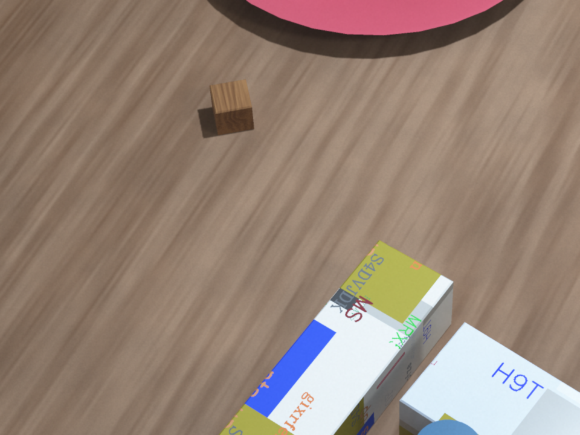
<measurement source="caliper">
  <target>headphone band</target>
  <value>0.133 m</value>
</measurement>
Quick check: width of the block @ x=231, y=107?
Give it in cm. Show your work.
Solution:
Depth ≈ 94.6 cm
Edges: (212, 110), (251, 103)
Apparent size = √((251 - 212)² + (110 - 103)²) = 40 px
Focal length ≈ 1760 px
Actual size = depth · apparent size / focal length = 94.6 · 40 / 1760 = 2.1 cm
